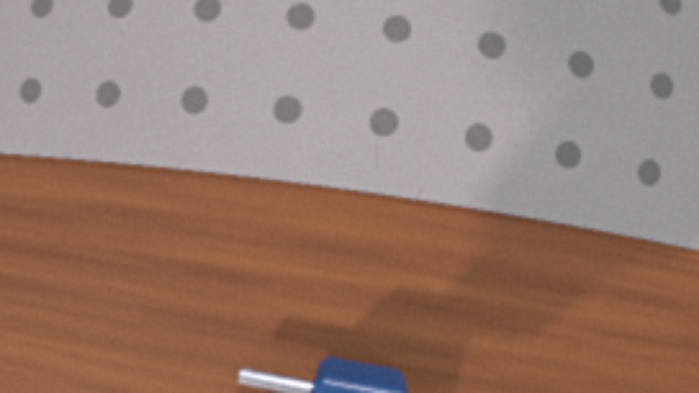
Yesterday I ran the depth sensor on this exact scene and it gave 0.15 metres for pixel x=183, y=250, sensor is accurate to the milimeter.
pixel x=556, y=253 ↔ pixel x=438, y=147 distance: 0.04 metres.
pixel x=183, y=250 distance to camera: 0.15 metres.
